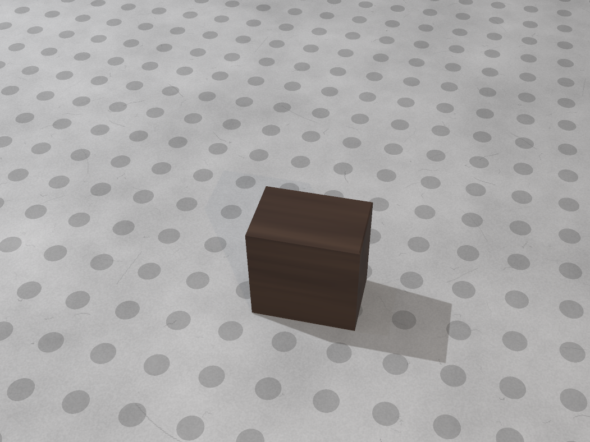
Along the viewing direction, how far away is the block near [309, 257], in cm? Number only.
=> 25.4
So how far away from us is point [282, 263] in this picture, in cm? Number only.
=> 26
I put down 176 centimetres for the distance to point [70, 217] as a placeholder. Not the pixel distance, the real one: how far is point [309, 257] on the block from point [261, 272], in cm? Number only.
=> 2.2
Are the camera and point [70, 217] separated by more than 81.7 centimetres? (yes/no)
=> no
